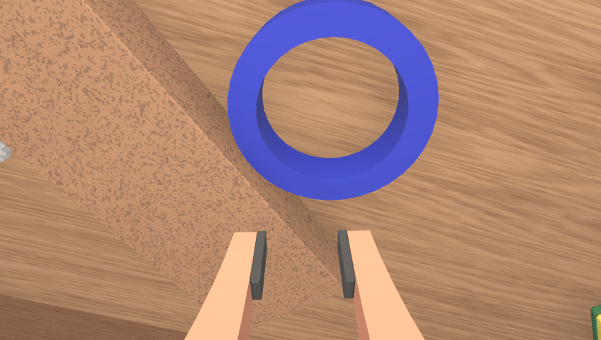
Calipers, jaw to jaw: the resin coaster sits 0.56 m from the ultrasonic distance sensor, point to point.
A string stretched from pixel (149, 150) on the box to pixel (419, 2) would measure 0.151 m.
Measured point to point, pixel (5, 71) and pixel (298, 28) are 0.133 m apart.
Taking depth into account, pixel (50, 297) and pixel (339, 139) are 0.279 m apart.
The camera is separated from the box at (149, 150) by 0.179 m.
